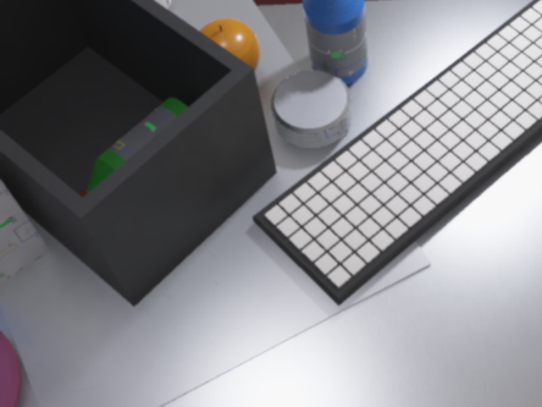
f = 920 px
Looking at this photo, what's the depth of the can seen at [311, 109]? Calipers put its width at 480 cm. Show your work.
480 cm can't be right, so I'll go by the picture.
Physical span ≈ 8.2 cm
Endpoints: (274, 116), (350, 101)
Span in pixels = sqrt((350 - 274)^2 + (116 - 101)^2) = 77 px
Depth = focal length * physical span / span in pixels = 920 * 8.2 / 77 = 98.0 cm
